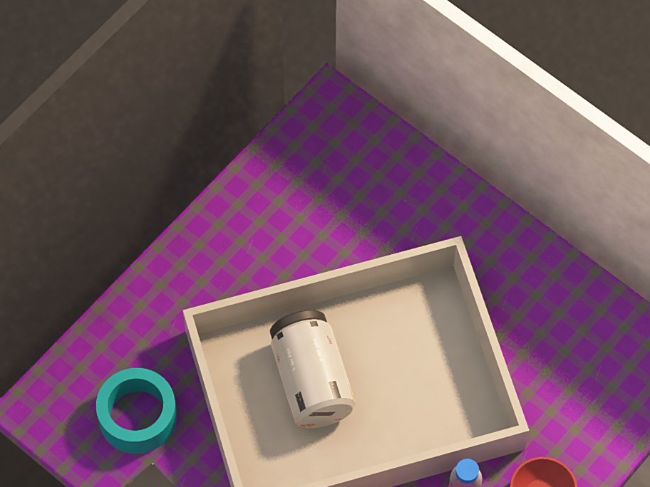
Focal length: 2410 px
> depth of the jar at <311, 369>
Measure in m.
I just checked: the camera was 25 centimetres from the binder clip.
3.25
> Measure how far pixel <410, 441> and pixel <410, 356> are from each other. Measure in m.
0.13
